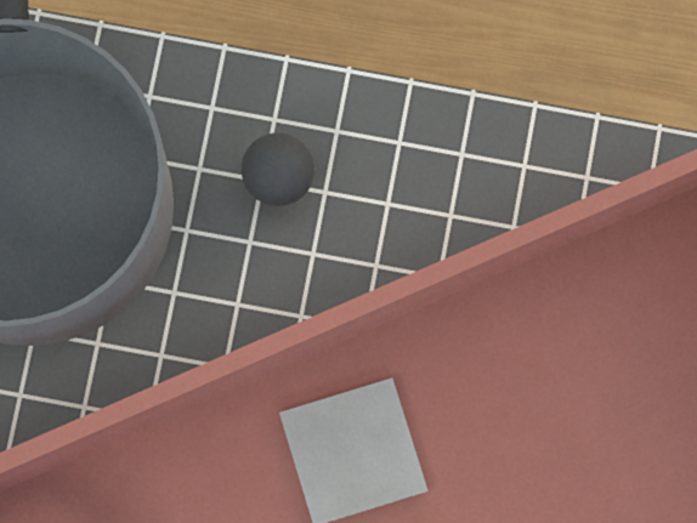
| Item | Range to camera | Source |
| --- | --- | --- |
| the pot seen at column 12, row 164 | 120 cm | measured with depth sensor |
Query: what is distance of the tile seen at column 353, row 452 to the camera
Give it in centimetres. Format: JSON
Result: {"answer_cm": 116.5}
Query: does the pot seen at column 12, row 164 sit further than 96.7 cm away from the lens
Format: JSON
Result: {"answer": true}
